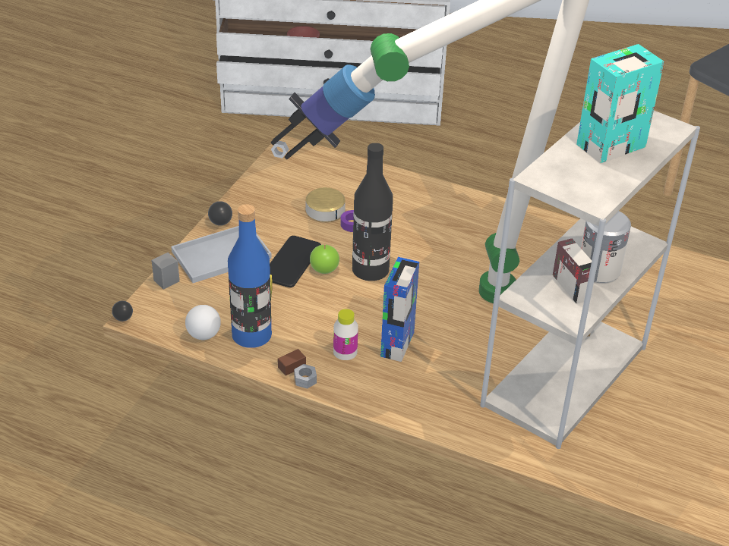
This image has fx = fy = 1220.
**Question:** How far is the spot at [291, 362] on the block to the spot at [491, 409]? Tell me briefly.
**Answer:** Around 0.38m, point to point.

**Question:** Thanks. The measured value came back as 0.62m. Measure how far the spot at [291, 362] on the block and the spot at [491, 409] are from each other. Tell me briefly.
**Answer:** According to the information above, 0.62m.

